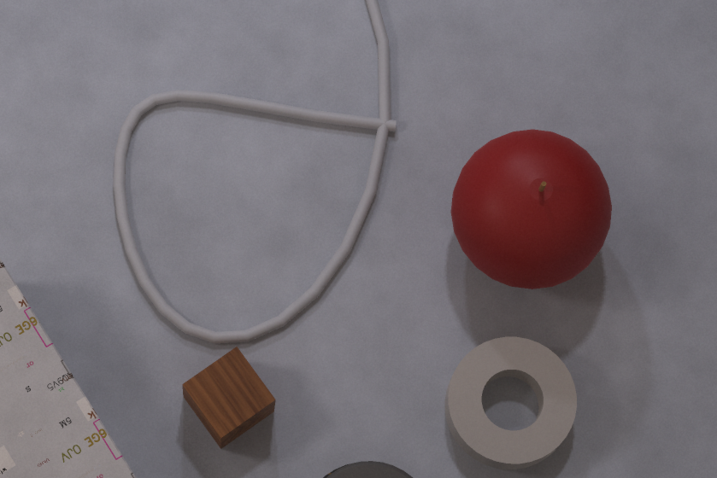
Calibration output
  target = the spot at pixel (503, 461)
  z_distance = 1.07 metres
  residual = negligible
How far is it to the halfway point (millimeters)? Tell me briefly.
It works out to 535 millimeters.

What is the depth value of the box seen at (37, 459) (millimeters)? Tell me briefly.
1010 millimeters.

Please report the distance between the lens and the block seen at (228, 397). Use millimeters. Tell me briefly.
That's 1057 millimeters.

